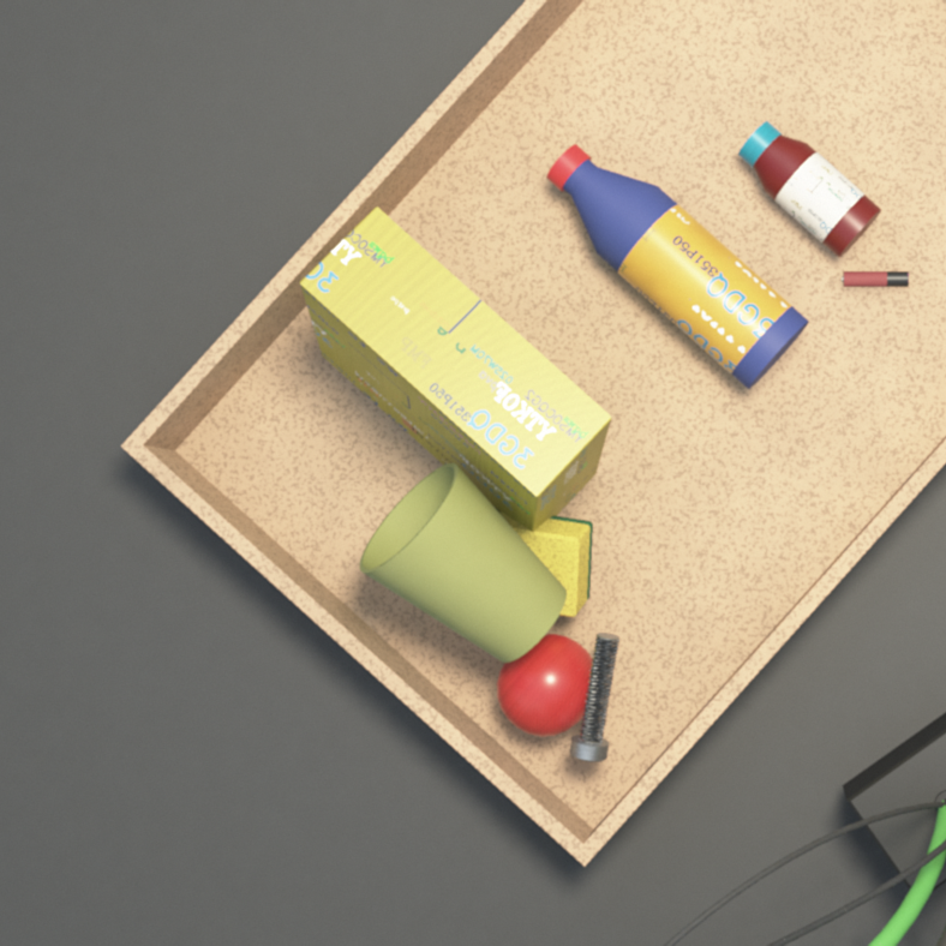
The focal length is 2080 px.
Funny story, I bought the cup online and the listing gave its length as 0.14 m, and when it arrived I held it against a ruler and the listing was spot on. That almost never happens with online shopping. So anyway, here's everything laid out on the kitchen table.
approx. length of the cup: 0.14 m
